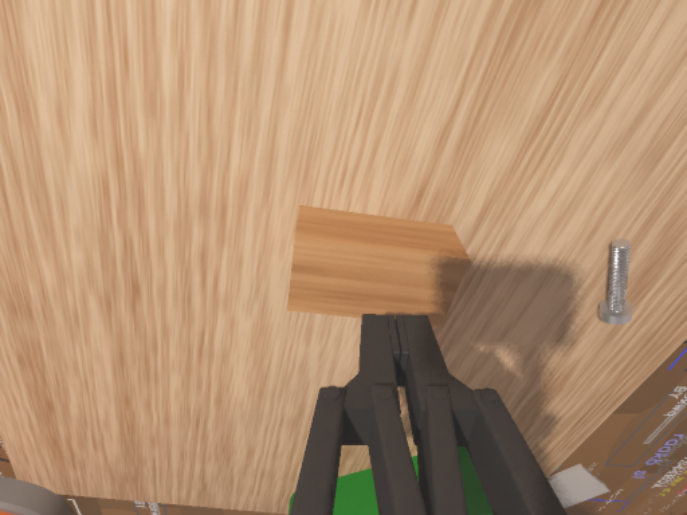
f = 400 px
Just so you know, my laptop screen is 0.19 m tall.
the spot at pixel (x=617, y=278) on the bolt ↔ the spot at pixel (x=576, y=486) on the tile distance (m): 0.23
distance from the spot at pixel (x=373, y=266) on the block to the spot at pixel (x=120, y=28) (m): 0.13
